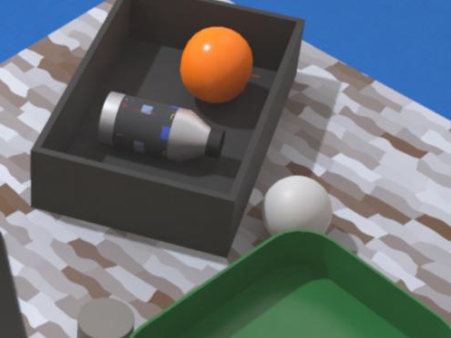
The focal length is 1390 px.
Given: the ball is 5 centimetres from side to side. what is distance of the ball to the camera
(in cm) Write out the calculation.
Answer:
Actual span = 5.0 cm (from the question)
Edges: (262, 206), (330, 203)
Span in the image = sqrt((330 - 262)^2 + (206 - 203)^2) = 68 px
Distance from the camera = focal length * actual span / span in the image = 1390 * 5.0 / 68 = 102.2 cm
